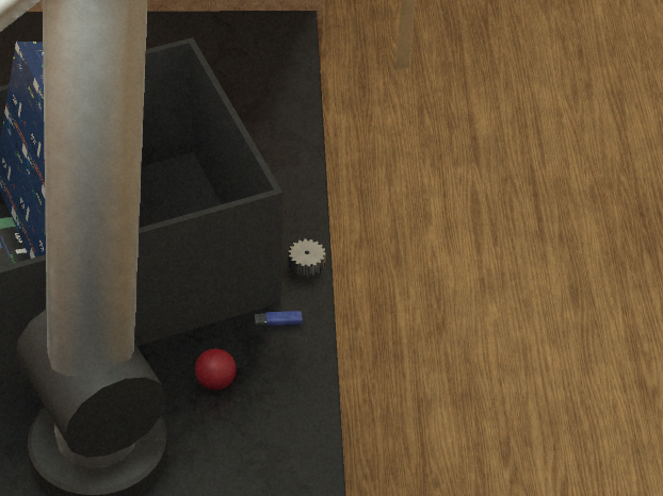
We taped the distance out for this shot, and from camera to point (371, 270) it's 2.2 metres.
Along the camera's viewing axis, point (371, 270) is 2.2 metres out.
